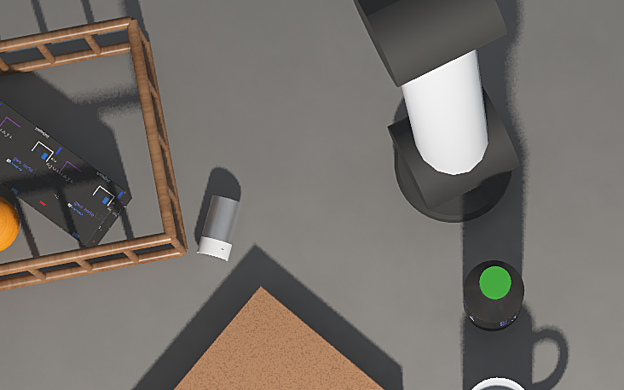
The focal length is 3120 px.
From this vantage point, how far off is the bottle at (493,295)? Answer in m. I'd estimate 2.98 metres.
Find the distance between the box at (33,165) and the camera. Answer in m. Approximately 3.18 metres.
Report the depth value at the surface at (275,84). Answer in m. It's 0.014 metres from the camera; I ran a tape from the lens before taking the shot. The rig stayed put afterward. Roughly 3.24 metres. The 0.014 metres figure must have the wrong number or unit.
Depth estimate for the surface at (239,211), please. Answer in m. The camera is 3.21 metres from the surface at (239,211).
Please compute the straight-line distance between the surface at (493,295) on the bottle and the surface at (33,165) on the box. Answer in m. Straight line: 0.51 metres.
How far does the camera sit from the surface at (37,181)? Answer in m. It's 3.18 metres away.
